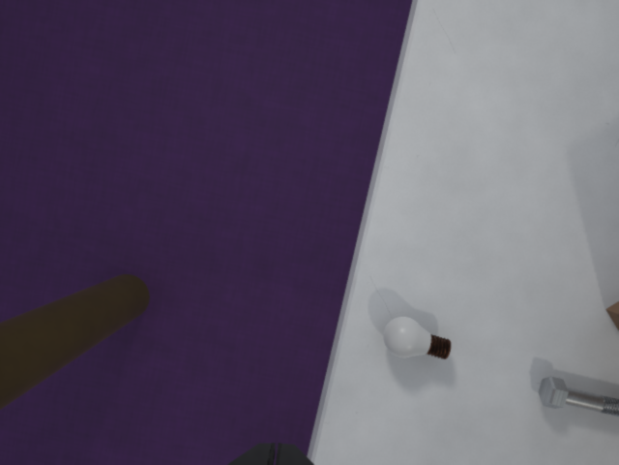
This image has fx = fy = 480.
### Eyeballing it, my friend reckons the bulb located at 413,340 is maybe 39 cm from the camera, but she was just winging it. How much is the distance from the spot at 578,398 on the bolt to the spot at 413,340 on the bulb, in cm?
10.3 cm.

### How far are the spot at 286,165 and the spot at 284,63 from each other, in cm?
19.2 cm.

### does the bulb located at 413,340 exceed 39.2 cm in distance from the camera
No.

